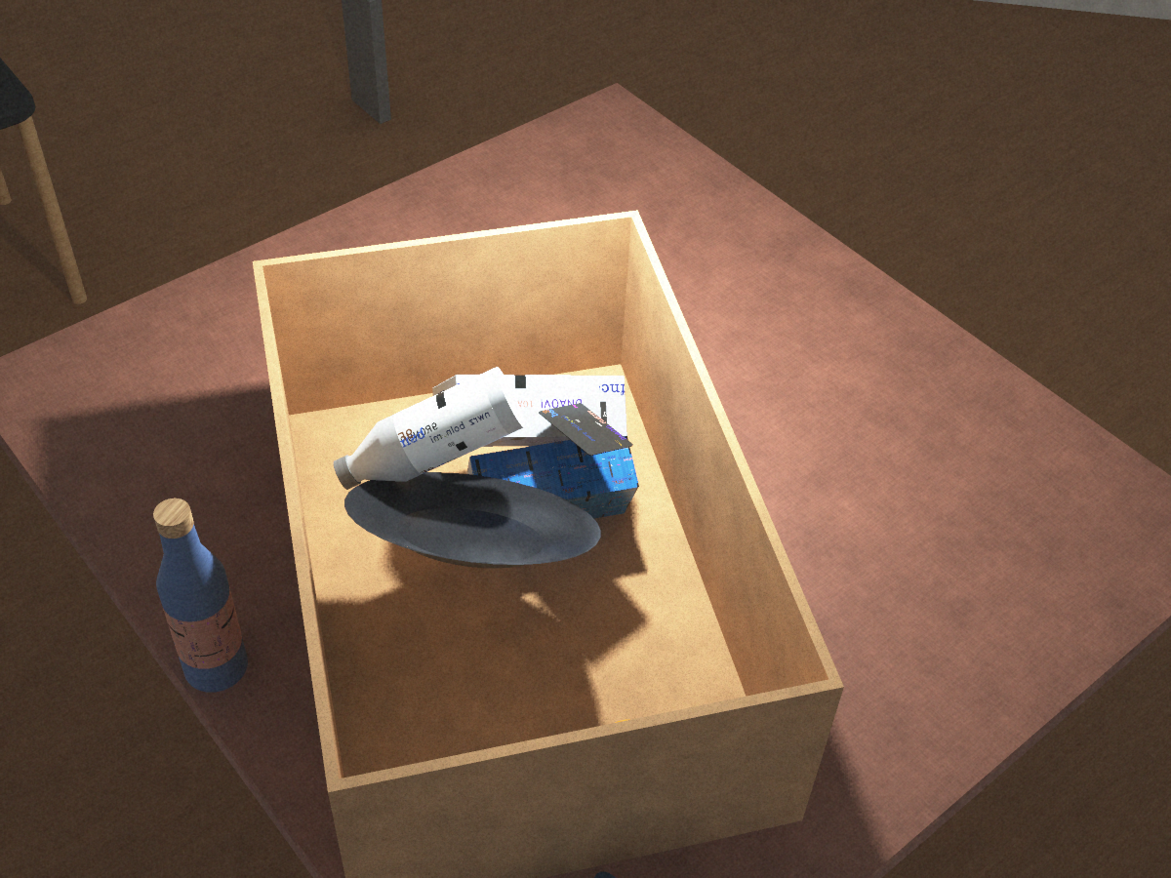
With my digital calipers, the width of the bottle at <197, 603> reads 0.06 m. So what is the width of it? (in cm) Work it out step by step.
True size = 6.0 cm (as stated)
So the width is 6.0 cm.
